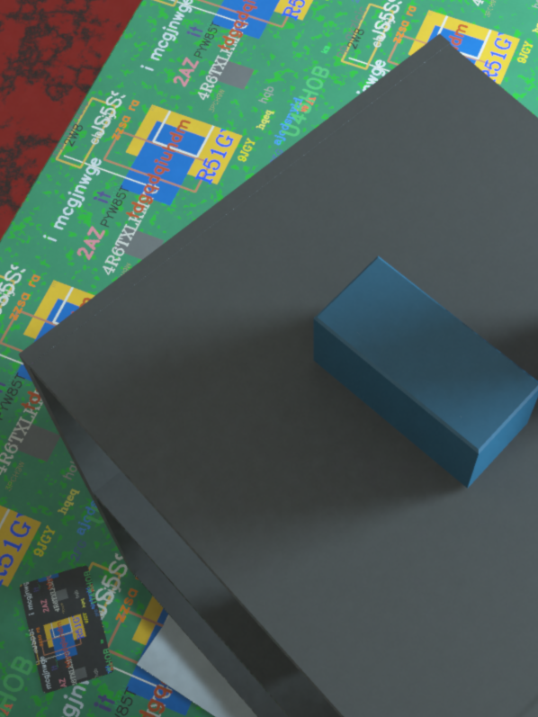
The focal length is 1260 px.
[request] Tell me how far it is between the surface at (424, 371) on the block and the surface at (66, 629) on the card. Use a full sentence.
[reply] Between the surface at (424, 371) on the block and the surface at (66, 629) on the card, the distance is 49.7 cm.
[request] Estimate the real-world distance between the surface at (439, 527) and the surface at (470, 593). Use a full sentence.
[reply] The direct distance between the surface at (439, 527) and the surface at (470, 593) works out to 3.3 cm.
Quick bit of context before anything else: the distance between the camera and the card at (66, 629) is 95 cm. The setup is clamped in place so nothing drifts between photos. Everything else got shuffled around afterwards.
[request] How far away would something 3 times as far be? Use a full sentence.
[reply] Going by the figure you gave, it's 285 cm.
